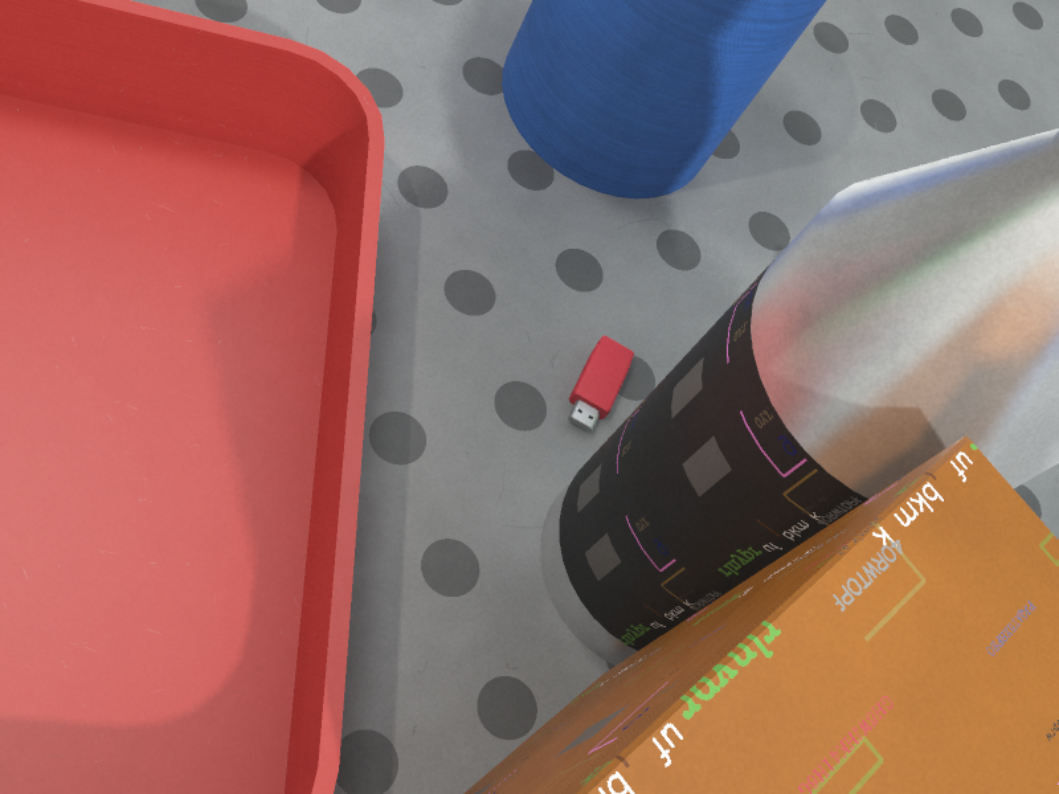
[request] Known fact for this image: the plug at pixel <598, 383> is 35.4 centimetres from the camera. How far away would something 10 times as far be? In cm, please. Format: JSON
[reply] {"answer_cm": 354}
